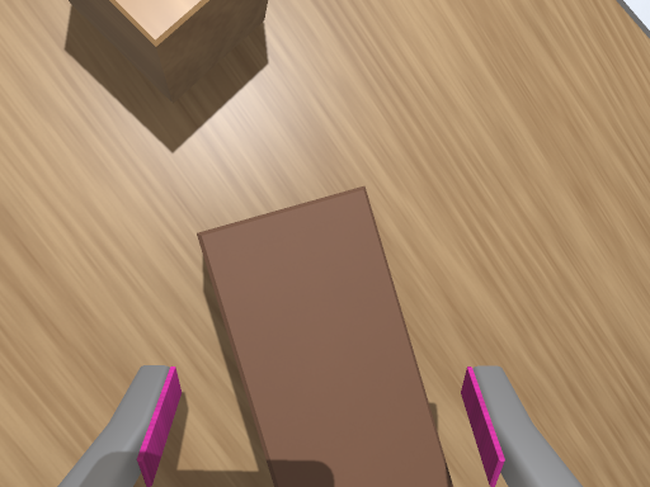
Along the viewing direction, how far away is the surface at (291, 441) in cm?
About 12.9 cm
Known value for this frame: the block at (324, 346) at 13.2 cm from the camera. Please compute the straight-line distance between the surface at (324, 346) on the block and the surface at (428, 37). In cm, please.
About 13.6 cm
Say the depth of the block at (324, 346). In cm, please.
13.2 cm
